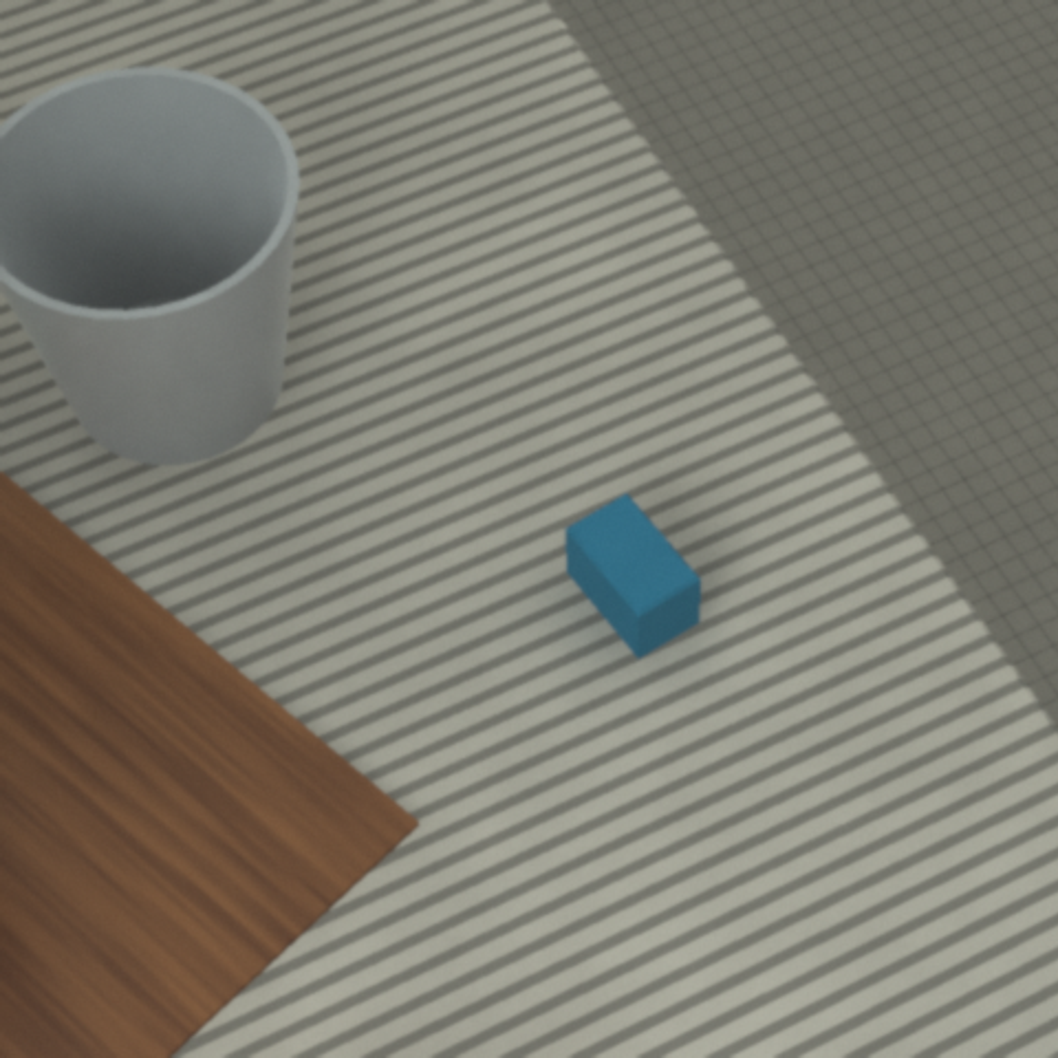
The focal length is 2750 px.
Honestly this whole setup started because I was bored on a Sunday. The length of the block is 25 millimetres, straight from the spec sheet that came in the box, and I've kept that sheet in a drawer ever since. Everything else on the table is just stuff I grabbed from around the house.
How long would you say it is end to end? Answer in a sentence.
The span of the block along its longest direction is 25 millimetres.
